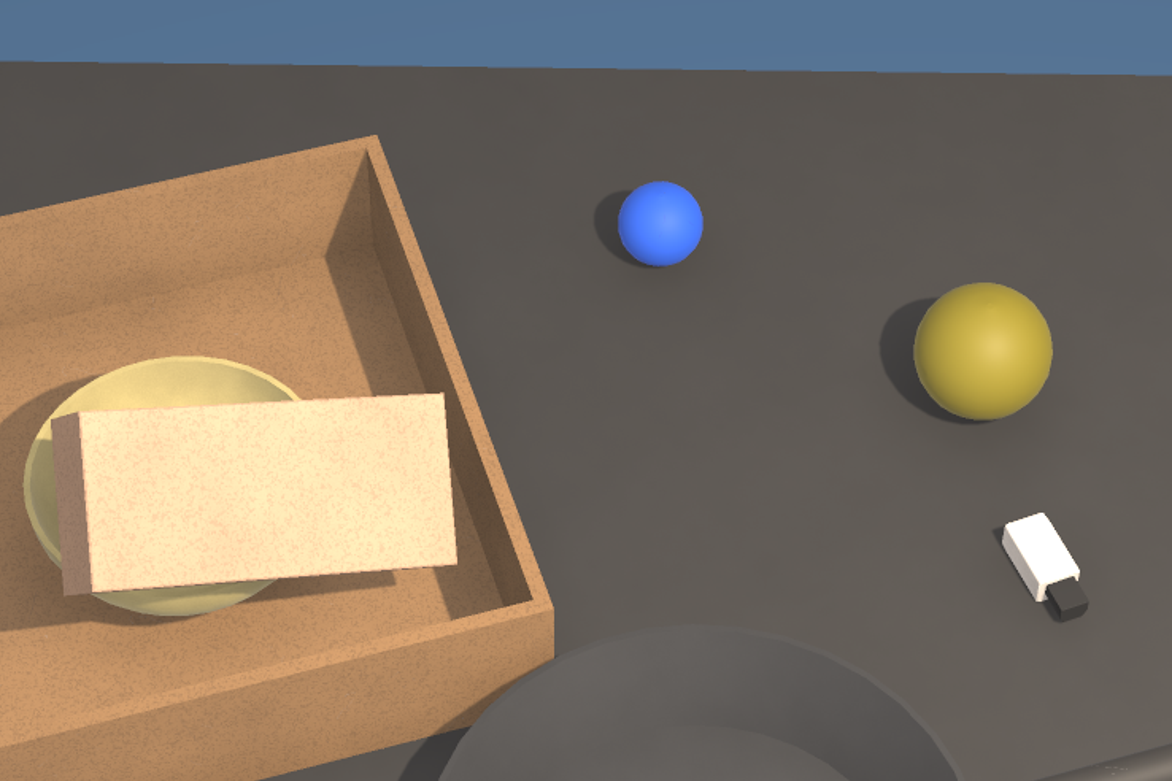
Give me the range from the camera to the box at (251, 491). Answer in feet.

4.6 feet

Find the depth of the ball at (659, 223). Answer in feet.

5.2 feet

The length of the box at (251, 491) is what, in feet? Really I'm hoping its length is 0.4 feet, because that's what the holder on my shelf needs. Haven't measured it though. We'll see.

0.6 feet

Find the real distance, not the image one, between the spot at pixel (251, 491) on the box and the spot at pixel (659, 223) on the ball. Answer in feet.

1 foot

